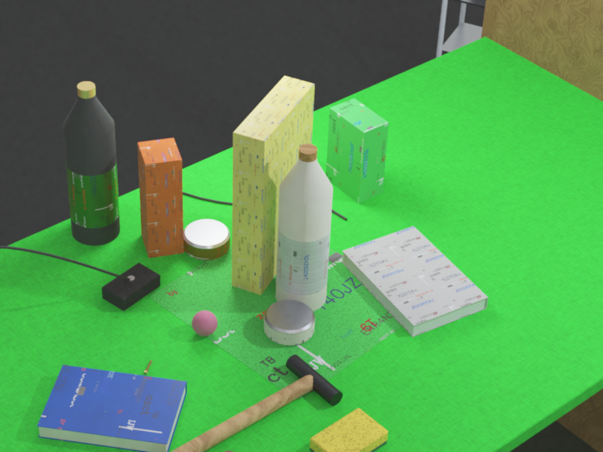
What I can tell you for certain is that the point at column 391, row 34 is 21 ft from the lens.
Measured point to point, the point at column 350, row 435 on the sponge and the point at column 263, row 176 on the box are 2 ft apart.
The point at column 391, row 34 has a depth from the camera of 21 ft.
